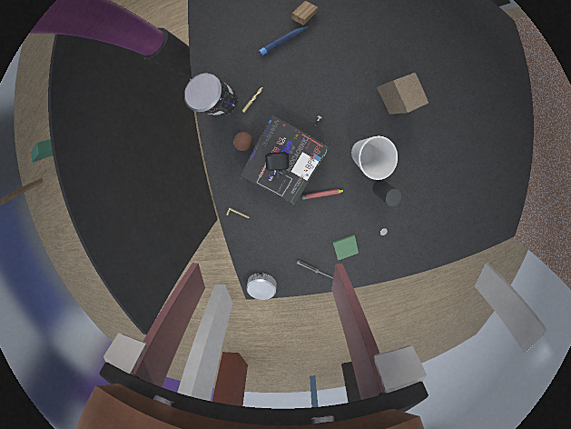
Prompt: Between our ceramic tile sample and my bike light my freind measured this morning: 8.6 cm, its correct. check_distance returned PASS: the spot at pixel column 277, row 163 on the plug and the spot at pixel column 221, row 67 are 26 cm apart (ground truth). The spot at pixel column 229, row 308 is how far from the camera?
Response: approx. 149.9 cm

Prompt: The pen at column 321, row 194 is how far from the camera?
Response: approx. 43.5 cm

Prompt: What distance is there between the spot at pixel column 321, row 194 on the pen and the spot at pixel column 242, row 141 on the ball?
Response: approx. 20.6 cm

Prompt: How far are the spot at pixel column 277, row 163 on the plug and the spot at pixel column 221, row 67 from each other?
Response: 26 cm

